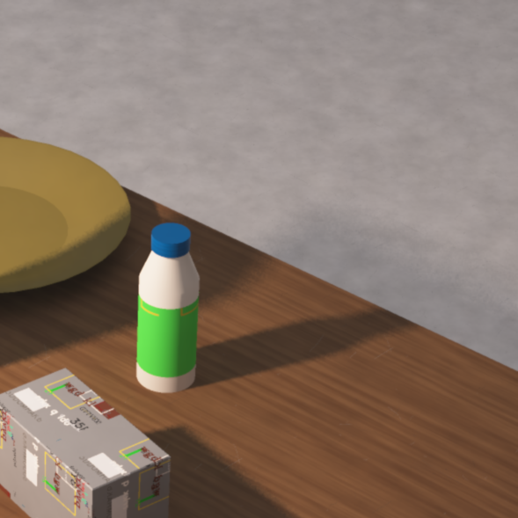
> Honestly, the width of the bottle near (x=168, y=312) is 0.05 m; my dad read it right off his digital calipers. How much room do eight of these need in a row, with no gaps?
0.4 m
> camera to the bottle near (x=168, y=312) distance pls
2.01 m
